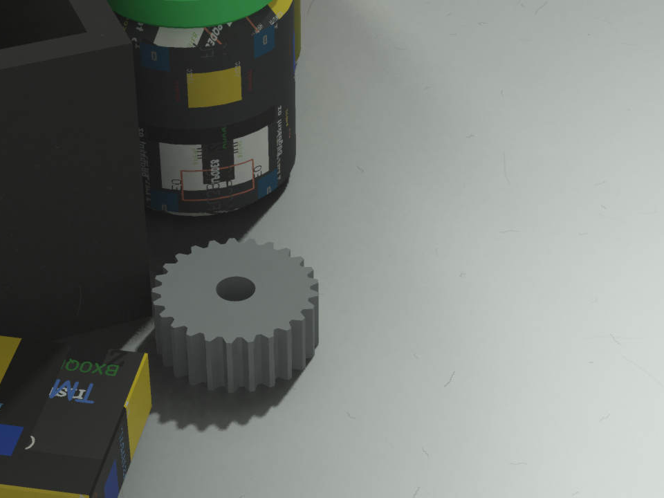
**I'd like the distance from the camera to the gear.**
676 millimetres

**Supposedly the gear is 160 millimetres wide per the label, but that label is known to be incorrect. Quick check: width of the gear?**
59 millimetres

